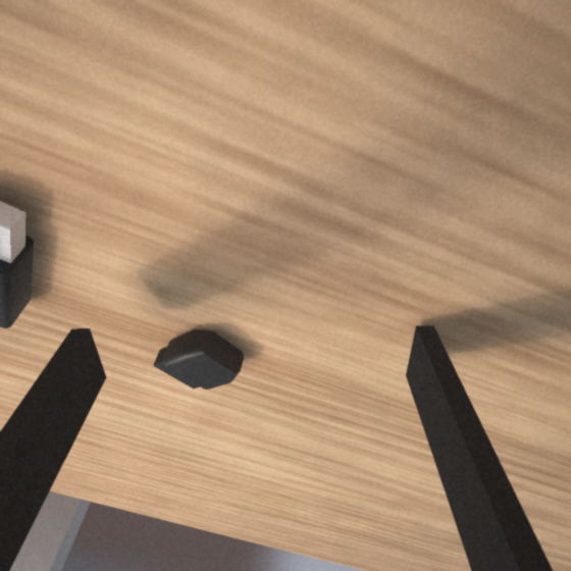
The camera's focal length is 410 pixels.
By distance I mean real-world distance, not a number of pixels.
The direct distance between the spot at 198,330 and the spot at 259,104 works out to 0.08m.
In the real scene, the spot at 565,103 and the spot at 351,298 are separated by 0.063m, point to point.
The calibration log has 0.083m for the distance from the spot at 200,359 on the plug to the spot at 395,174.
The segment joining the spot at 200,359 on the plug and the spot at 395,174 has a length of 0.083m.
